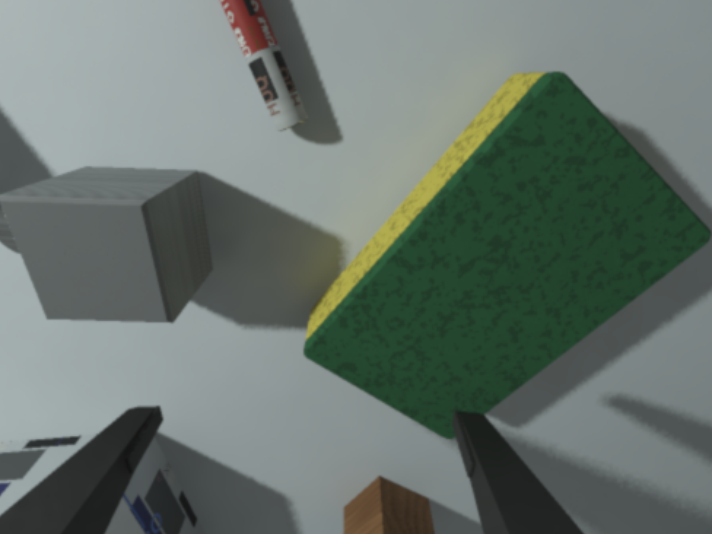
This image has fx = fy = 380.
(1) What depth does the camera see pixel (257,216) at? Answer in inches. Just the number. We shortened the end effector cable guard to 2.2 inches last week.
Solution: 5.5
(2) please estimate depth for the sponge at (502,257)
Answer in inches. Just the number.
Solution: 4.6
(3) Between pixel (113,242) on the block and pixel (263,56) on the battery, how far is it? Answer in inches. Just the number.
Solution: 2.6
